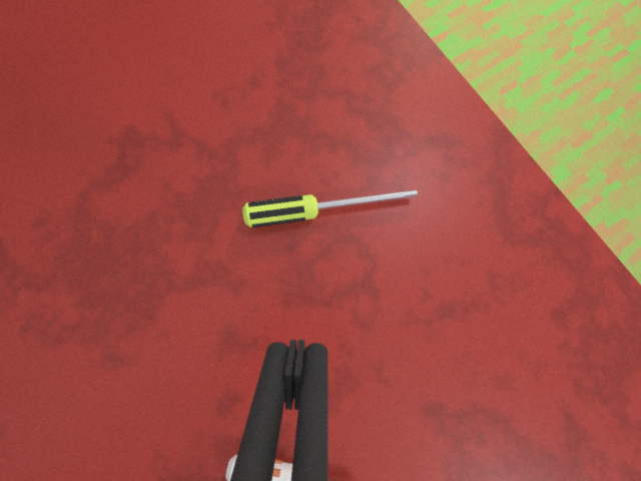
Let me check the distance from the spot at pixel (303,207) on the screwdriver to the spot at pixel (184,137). Around 11.6 cm.
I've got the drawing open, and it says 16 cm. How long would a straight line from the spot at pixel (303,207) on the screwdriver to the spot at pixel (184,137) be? The stated value is 16 cm.
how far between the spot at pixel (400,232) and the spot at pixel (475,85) 149.1 cm
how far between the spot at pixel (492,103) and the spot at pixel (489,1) It comes to 55.8 cm.
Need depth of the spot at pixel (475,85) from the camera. That's 150.3 cm.
